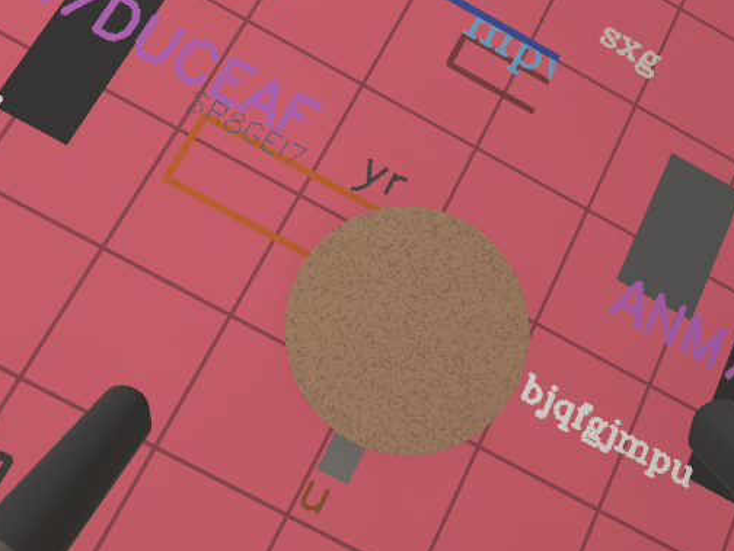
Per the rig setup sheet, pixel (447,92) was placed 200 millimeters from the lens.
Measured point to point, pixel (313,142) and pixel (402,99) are 40 millimeters apart.
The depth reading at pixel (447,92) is 200 millimeters.
